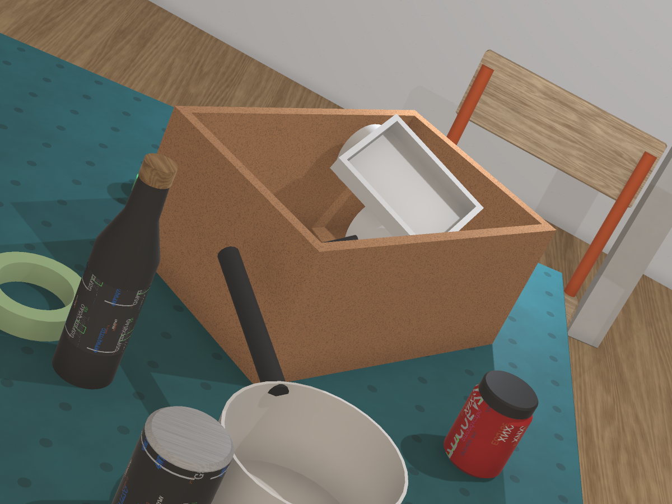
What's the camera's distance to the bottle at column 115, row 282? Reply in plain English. I'd estimate 1123 mm.
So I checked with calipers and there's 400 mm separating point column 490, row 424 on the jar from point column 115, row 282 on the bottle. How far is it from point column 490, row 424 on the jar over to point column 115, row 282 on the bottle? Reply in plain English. 400 mm
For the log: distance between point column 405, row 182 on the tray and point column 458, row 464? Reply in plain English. Straight line: 342 mm.
